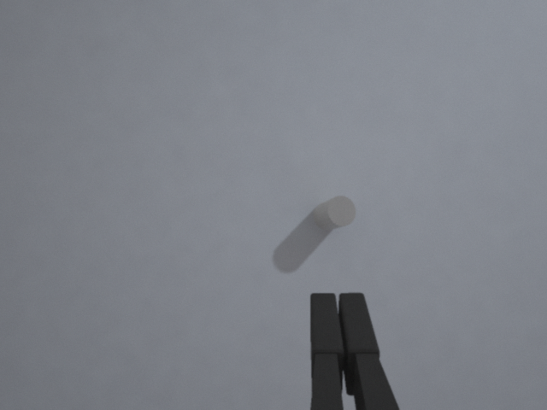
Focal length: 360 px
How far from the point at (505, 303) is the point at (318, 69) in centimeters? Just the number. 22
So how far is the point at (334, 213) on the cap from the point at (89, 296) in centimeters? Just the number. 13.8
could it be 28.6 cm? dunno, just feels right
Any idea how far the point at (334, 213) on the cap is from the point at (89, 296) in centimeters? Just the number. 13.8
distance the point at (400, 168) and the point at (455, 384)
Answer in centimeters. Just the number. 15.3
